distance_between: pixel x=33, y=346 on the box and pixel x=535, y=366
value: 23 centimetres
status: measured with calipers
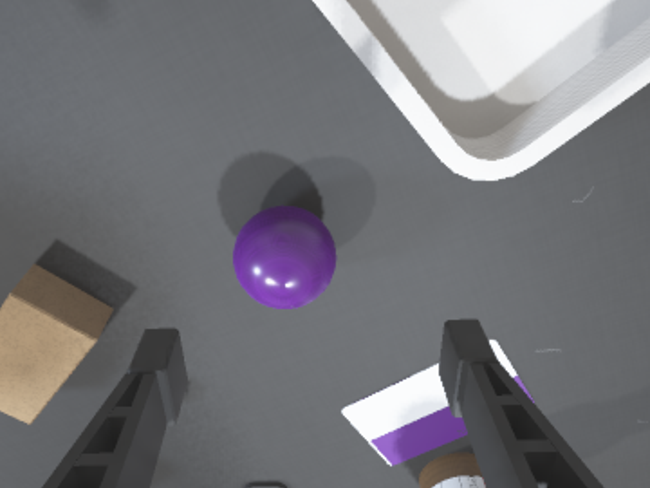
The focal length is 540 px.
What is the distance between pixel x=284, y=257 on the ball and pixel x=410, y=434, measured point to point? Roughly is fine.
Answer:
I get 15 centimetres.
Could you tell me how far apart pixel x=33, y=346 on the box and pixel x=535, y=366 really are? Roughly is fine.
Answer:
Straight line: 23 centimetres.
